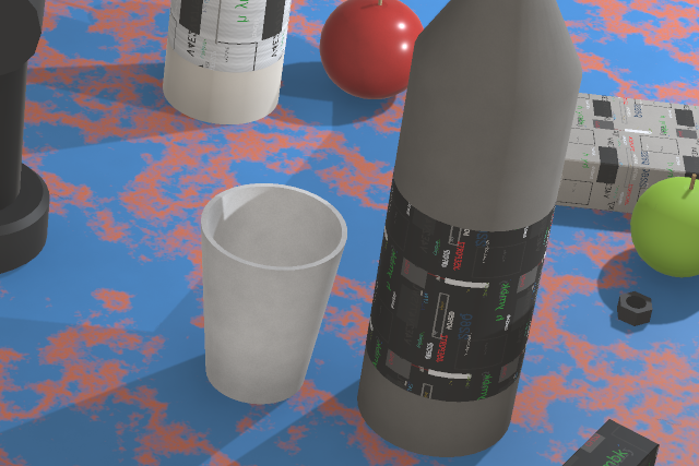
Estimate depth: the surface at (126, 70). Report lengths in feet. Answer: 6
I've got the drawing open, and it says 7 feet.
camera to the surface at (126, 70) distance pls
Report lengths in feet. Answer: 7
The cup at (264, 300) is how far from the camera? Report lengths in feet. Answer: 6
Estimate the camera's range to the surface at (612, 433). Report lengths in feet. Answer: 6
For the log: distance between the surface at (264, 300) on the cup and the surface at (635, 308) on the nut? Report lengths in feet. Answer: 1
